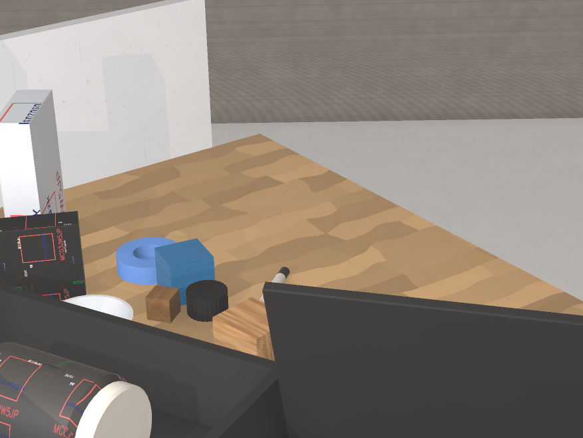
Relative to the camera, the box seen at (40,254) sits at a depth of 1135 mm.
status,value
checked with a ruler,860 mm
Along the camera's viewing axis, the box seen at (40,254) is 860 mm out.
